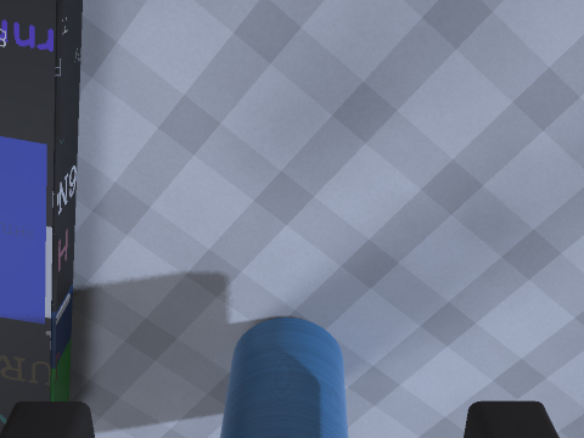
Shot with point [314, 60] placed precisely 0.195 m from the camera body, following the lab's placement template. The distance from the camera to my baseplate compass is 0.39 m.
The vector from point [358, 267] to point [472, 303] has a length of 0.042 m.
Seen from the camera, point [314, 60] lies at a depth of 0.195 m.
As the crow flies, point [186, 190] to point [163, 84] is 0.034 m.
